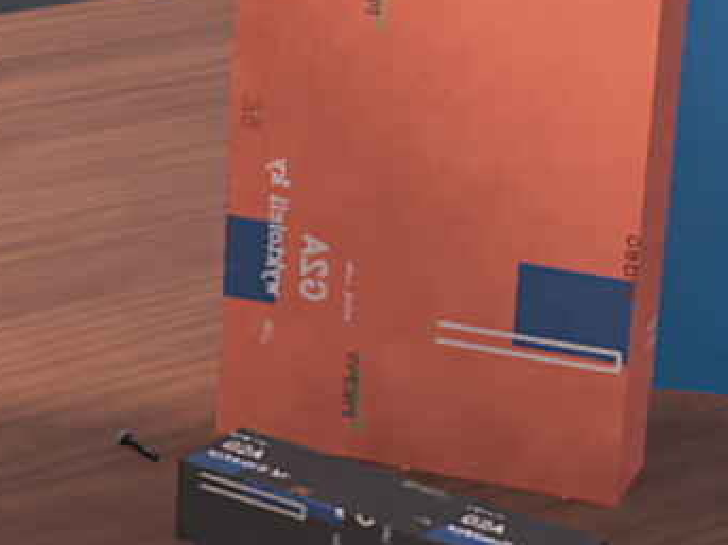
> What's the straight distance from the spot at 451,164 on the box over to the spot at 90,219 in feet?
About 1.3ft, straight-line.
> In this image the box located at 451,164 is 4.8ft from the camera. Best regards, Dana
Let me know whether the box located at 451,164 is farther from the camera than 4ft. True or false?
True.
